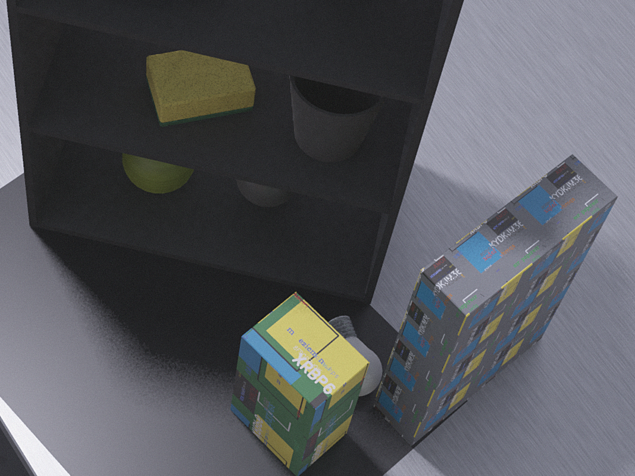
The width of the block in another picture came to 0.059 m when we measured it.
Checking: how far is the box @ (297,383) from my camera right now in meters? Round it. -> around 1.3 m
